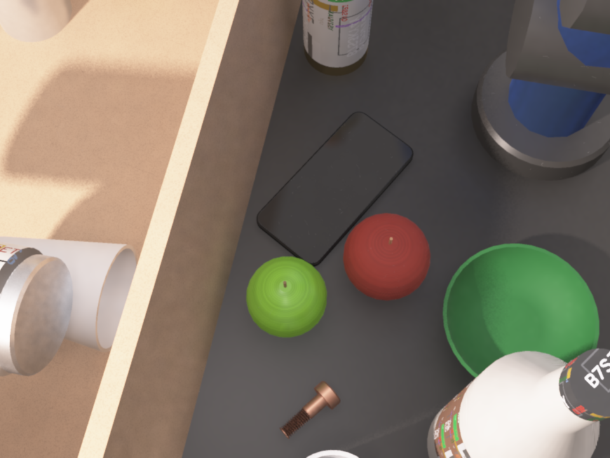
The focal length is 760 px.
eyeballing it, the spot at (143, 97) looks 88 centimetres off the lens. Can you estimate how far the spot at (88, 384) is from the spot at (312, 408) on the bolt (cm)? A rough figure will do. 19
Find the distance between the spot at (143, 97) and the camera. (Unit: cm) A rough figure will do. 73
